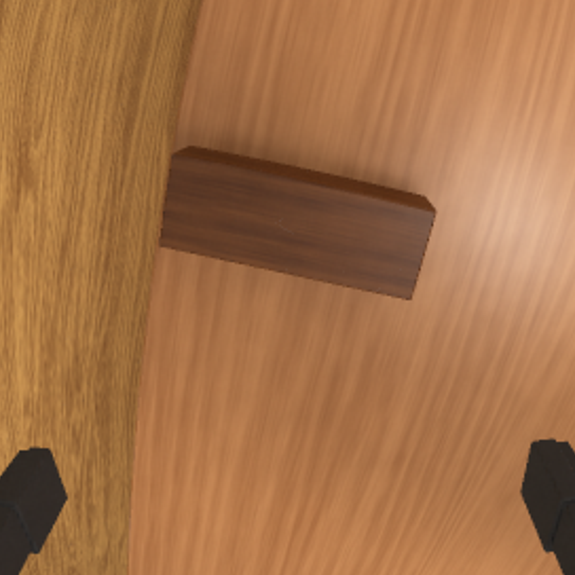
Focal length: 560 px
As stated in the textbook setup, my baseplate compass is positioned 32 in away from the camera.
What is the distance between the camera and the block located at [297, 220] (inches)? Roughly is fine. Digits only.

11

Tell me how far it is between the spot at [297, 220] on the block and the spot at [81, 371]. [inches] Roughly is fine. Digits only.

42

